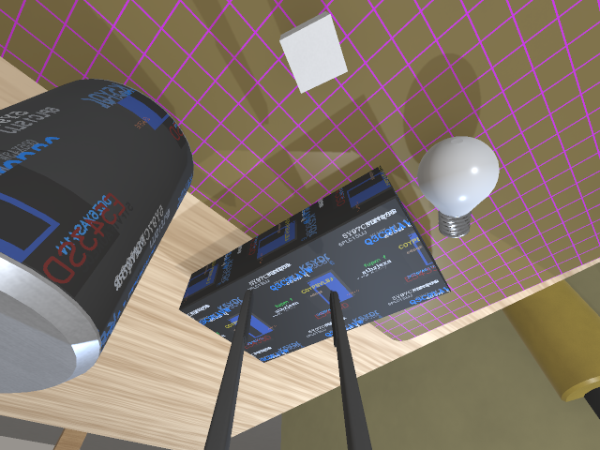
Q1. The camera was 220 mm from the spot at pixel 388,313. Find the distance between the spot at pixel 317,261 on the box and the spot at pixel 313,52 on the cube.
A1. A straight line from the spot at pixel 317,261 on the box to the spot at pixel 313,52 on the cube would be 113 mm long.

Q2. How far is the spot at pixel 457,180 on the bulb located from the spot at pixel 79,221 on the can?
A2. Straight-line distance, the spot at pixel 457,180 on the bulb to the spot at pixel 79,221 on the can: 160 mm.

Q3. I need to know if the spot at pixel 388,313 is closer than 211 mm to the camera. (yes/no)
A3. no

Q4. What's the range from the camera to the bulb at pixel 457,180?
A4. Relative to the camera, the bulb at pixel 457,180 sits at a depth of 148 mm.

